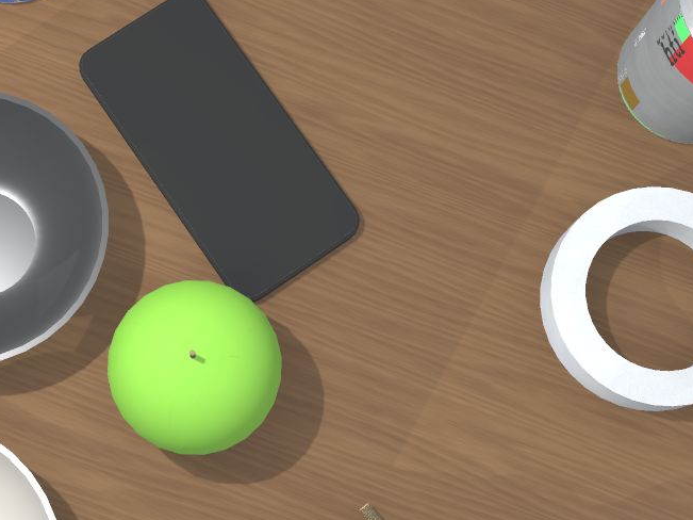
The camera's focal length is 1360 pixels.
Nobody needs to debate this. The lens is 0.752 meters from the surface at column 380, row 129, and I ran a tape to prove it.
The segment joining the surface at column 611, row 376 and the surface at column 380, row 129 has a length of 0.181 meters.
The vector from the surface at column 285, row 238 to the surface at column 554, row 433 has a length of 0.175 meters.
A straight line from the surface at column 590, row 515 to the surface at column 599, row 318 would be 0.104 meters long.
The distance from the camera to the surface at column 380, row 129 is 0.752 meters.
